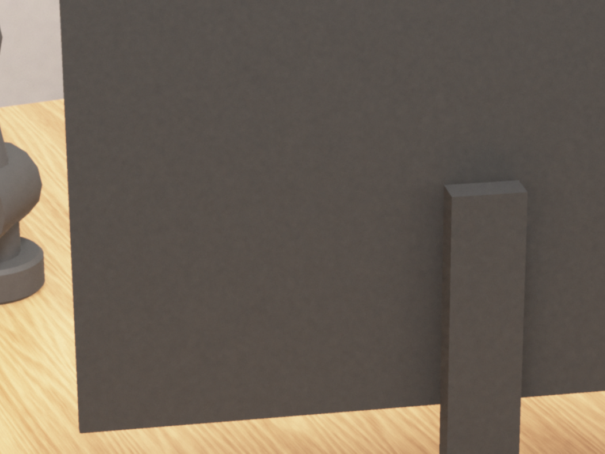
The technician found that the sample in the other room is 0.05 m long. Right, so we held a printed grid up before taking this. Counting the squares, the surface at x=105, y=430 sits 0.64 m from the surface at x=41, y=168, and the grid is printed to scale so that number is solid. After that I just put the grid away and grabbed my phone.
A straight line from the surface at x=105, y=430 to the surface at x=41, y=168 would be 0.64 m long.
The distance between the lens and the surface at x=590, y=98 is 1.19 m.
